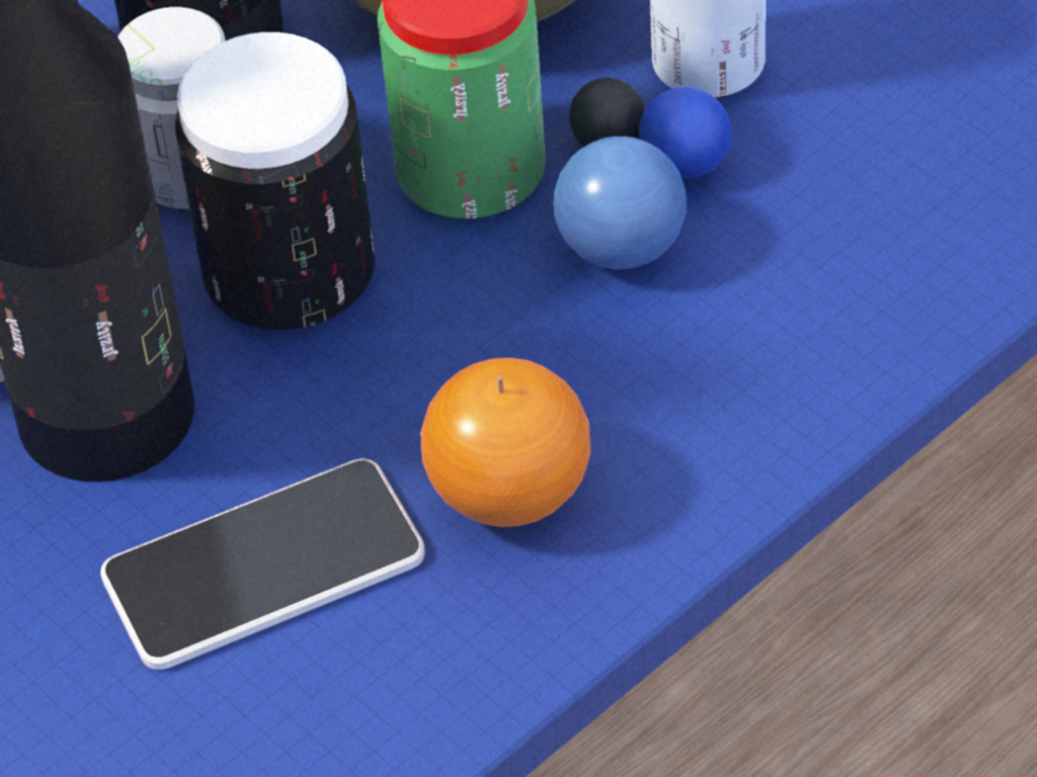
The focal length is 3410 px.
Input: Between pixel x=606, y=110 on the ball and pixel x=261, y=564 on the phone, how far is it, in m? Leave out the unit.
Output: 0.31
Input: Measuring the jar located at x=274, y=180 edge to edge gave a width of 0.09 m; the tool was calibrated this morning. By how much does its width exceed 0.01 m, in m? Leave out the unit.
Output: 0.08
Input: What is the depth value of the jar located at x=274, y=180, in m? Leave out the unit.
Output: 1.7
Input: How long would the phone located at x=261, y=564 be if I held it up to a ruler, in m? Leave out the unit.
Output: 0.15
